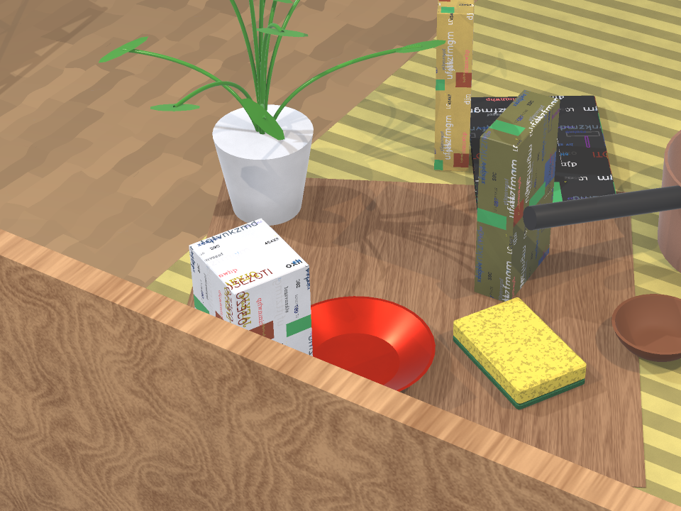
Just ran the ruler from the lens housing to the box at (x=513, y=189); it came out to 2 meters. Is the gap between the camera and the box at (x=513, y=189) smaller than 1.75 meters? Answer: Nope
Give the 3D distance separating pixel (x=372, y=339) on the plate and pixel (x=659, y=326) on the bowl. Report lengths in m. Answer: 0.36 meters
